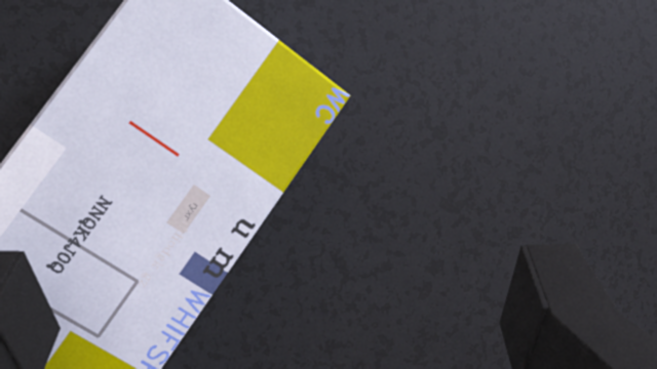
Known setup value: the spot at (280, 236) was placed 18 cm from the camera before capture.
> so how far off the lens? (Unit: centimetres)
18 cm
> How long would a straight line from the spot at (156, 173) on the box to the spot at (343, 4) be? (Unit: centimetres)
8.7 cm
